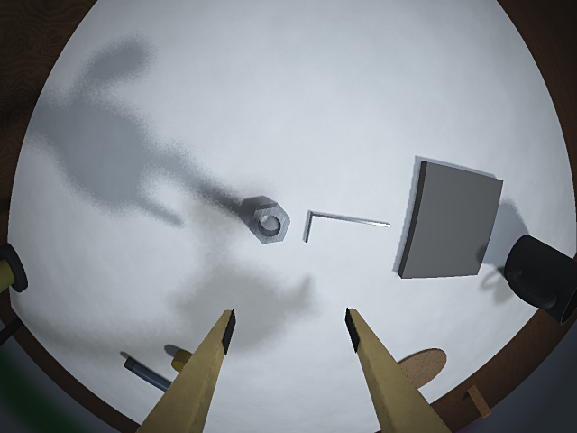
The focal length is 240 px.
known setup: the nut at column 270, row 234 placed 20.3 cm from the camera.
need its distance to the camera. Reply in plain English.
The nut at column 270, row 234 has a depth from the camera of 20.3 cm.
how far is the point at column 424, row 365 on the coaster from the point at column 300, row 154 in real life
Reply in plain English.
The direct distance between the point at column 424, row 365 on the coaster and the point at column 300, row 154 works out to 36 cm.
